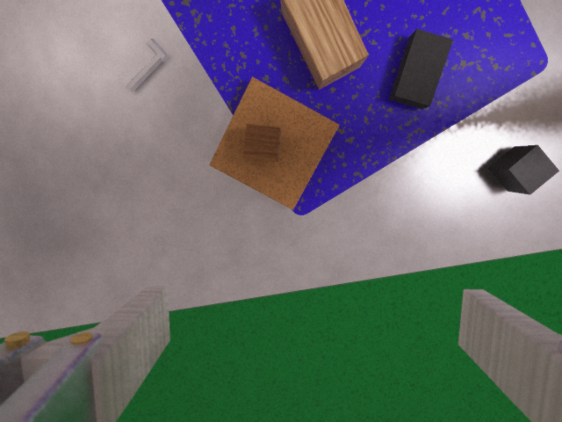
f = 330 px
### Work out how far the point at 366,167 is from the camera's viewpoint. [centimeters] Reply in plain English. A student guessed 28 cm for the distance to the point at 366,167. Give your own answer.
The camera sees the point at 366,167 at a depth of 37.6 centimeters.

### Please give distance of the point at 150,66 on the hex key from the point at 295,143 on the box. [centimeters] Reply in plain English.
The point at 150,66 on the hex key and the point at 295,143 on the box are 18.2 centimeters apart.

